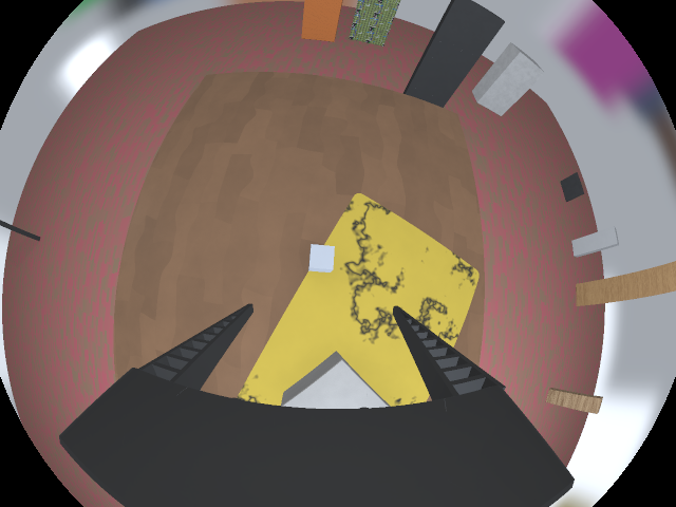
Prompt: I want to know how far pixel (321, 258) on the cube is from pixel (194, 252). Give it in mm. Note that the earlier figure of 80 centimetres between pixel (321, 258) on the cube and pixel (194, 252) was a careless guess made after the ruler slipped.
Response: Around 172 mm.

